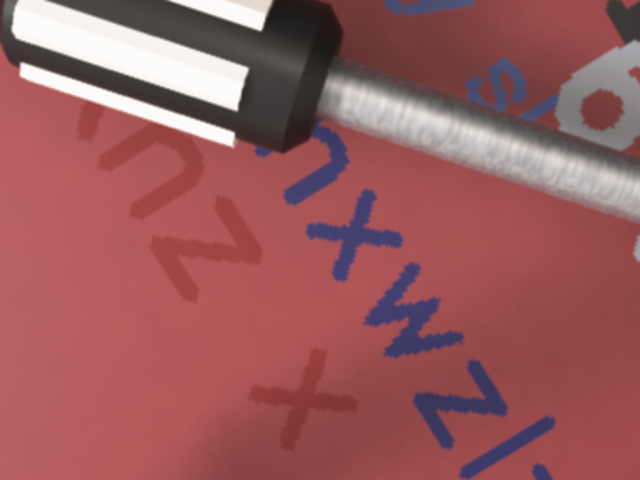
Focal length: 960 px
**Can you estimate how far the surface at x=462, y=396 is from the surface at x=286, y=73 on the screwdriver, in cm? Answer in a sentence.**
The vector from the surface at x=286, y=73 on the screwdriver to the surface at x=462, y=396 has a length of 6 cm.

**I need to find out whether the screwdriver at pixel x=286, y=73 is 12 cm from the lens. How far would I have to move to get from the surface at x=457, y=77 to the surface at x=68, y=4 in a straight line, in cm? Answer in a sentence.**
The 3D distance between the surface at x=457, y=77 and the surface at x=68, y=4 comes to 6 cm.

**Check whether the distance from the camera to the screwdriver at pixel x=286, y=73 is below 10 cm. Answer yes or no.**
No.

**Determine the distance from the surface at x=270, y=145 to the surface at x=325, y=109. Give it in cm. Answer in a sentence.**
The Euclidean distance from the surface at x=270, y=145 to the surface at x=325, y=109 measures 1 cm.

